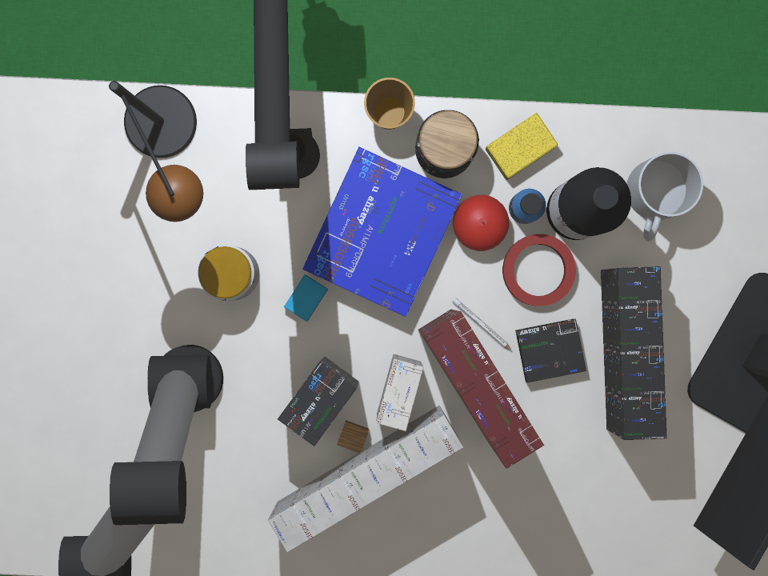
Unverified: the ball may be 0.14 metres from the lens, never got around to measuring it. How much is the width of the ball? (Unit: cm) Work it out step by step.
Distance ≈ 186.5 cm
Edges: (146, 193), (202, 193)
Span in the image = 202 − 146 = 56 px
Focal length ≈ 1530 px
True span = distance × span in the image ÷ focal length = 186.5 × 56 ÷ 1530 = 6.8 cm
